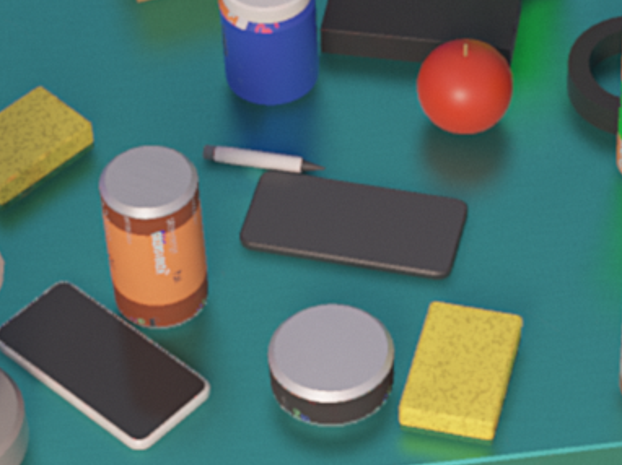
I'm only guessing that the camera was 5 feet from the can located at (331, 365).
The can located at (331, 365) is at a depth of 6 feet.
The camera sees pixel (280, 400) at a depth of 6 feet.
